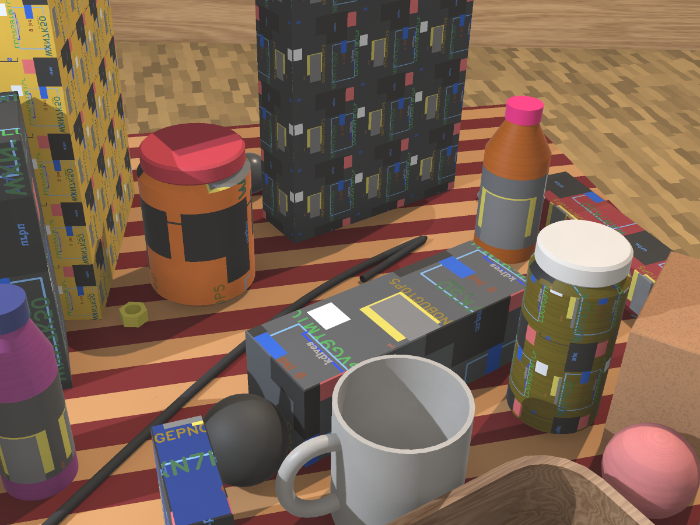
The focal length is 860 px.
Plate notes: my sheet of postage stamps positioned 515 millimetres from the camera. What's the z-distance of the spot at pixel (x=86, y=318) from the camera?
It's 671 millimetres away.
